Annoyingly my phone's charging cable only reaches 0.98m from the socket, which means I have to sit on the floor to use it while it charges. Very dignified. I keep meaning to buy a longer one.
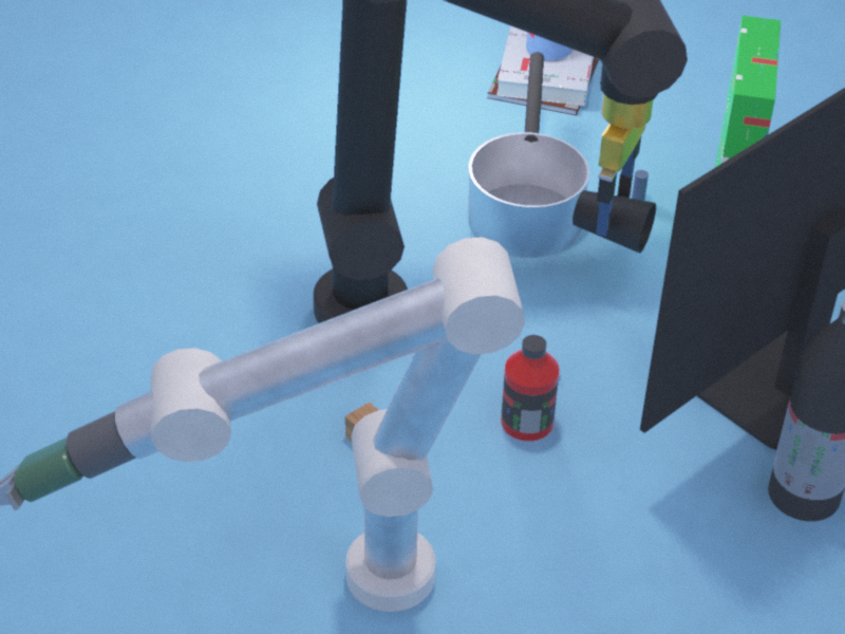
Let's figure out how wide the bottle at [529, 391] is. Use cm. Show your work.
Depth ≈ 198.1 cm
Endpoints: (503, 385), (556, 390)
Span in the image = √((556 - 503)² + (390 - 385)²) = 53 px
Focal length ≈ 1610 px
Physical span = depth × span in the image / focal length = 198.1 × 53 / 1610 = 6.5 cm
